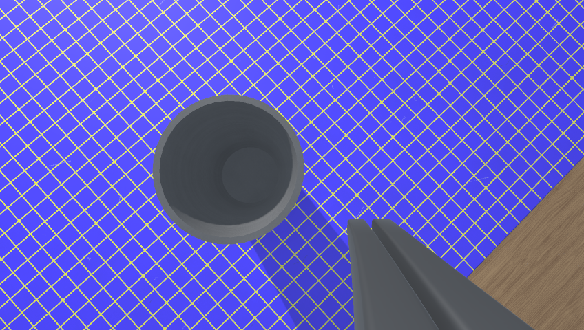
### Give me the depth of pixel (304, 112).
About 0.206 metres

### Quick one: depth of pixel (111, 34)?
About 0.206 metres

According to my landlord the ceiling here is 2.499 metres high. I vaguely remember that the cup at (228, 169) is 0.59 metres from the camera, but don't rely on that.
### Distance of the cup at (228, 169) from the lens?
About 0.197 metres

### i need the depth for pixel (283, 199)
About 0.135 metres

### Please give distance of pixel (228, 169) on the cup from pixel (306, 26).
About 0.125 metres

